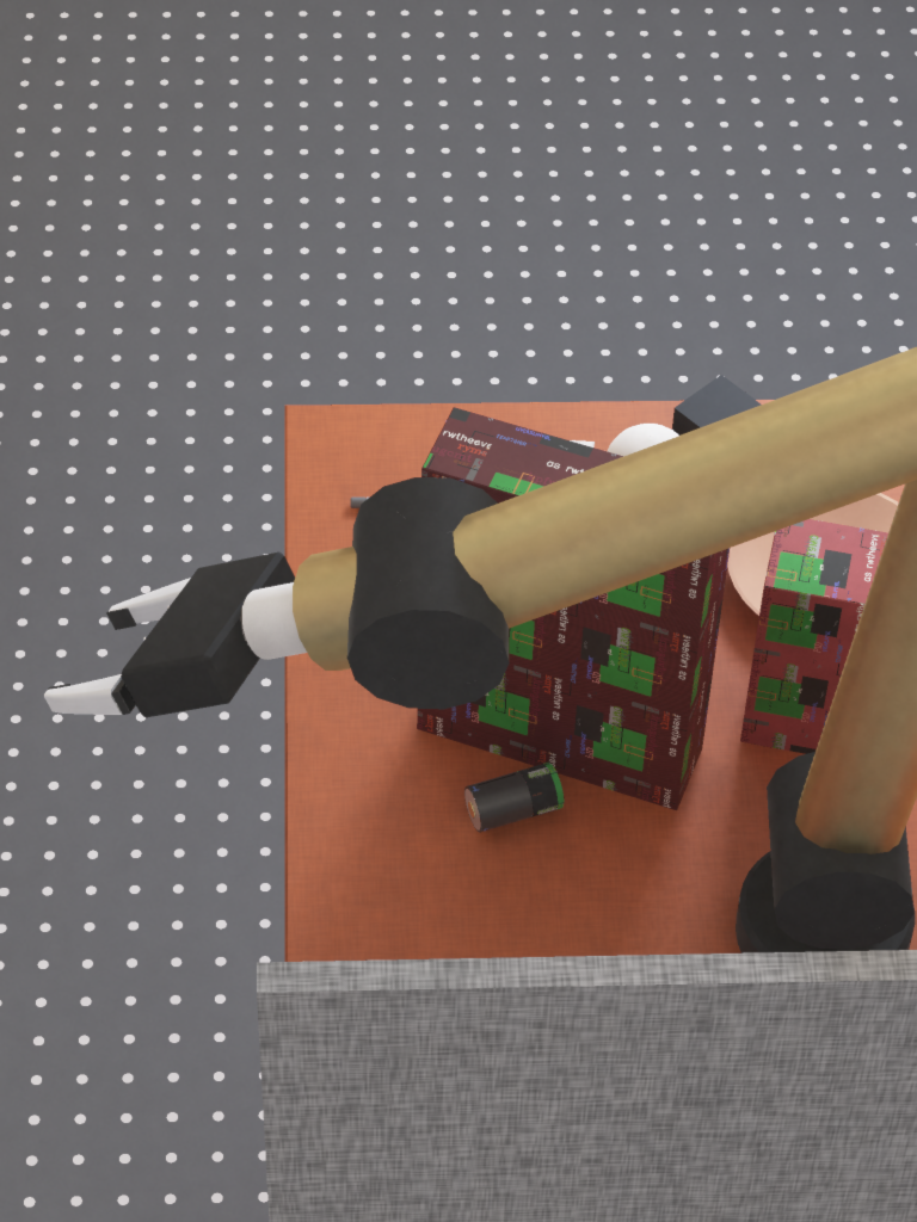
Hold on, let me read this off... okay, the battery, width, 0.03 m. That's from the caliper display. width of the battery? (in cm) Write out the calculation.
Actual span = 3.0 cm (your figure)
Answer: 3.0 cm
